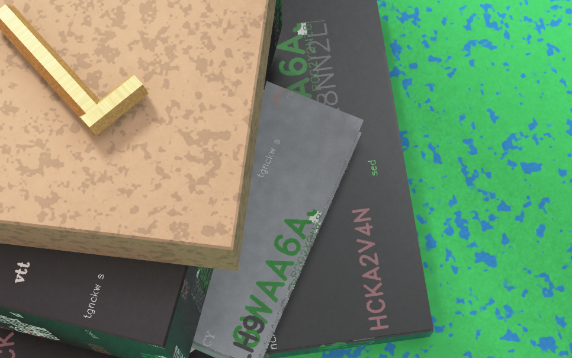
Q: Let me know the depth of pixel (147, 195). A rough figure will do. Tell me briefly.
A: 35 cm from the camera.
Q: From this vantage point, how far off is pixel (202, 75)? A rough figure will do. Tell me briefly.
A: Estimated at 37 cm.
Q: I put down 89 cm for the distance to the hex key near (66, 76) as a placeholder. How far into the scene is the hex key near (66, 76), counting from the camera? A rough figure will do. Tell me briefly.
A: 36 cm or so.
